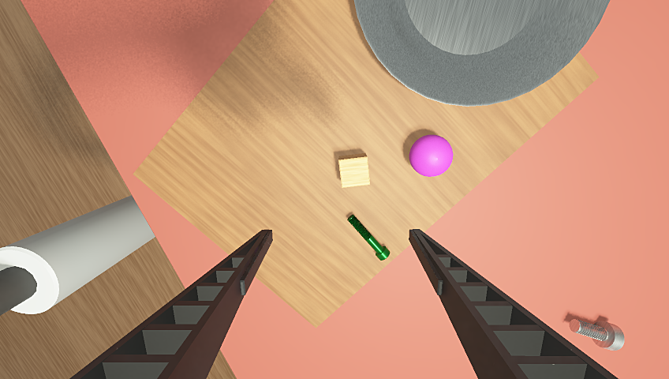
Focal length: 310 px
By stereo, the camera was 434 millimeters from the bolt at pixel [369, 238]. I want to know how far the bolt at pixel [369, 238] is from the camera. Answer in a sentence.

The camera depth at the bolt at pixel [369, 238] is 434 millimeters.

